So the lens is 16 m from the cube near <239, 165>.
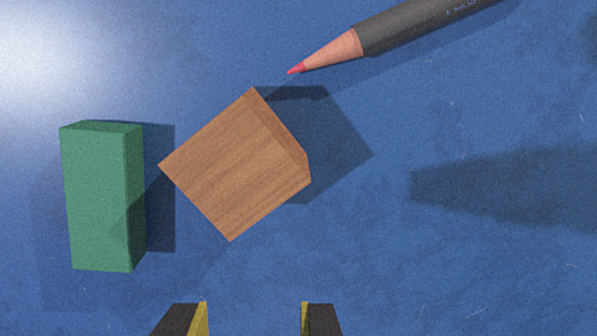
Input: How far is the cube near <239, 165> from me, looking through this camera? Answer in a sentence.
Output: That 16 m doesn't fit this picture. I'd estimate 16 centimeters.
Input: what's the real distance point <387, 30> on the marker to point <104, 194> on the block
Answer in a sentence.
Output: It comes to 16 centimeters.
